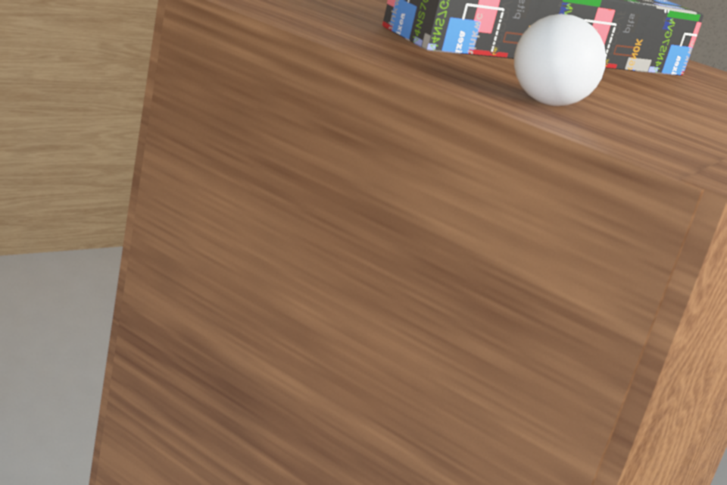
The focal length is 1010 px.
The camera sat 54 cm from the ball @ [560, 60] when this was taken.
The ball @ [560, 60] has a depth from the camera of 54 cm.
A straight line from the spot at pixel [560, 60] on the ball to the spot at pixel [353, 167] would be 13 cm long.
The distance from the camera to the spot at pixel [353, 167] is 59 cm.
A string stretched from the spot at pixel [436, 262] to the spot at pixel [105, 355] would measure 330 cm.
